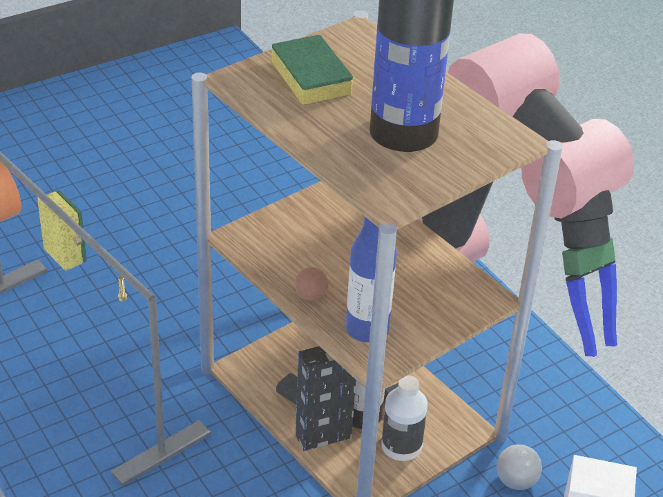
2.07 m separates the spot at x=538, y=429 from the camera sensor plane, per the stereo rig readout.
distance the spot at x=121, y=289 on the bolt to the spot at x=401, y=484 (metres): 0.5
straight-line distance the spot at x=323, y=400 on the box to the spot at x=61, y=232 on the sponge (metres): 0.45
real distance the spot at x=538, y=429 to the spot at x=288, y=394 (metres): 0.39
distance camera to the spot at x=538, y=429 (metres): 2.07
